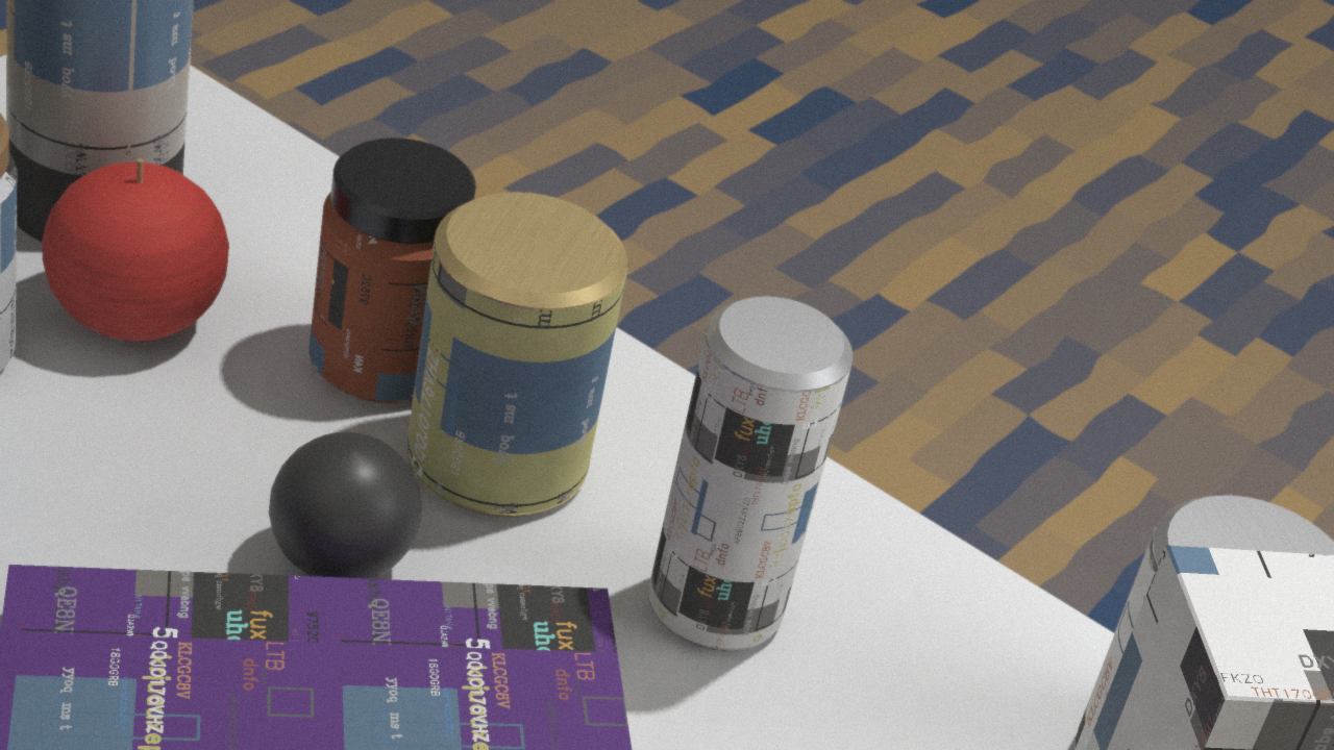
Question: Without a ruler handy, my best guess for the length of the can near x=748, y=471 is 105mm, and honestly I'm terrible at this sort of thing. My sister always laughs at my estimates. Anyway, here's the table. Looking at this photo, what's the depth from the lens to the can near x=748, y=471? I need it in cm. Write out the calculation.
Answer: Physical size ≈ 13.9 cm
Opposite edges: (703, 647), (790, 300)
Size in pixels = sqrt((790 - 703)^2 + (647 - 300)^2) = 358 px
Focal length ≈ 2440 px
Distance from the camera = focal length * physical size / size in pixels = 2440 * 13.9 / 358 = 94.7 cm
